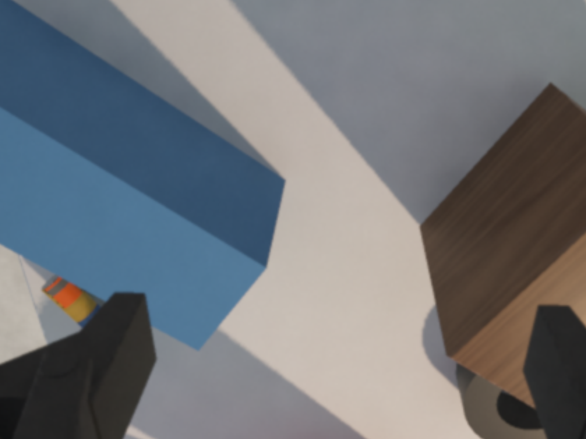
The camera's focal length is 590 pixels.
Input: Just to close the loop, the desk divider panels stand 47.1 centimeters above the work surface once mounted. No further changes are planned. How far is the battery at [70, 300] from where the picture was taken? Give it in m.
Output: Estimated at 0.235m.
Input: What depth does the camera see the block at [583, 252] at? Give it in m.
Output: It's 0.136m away.
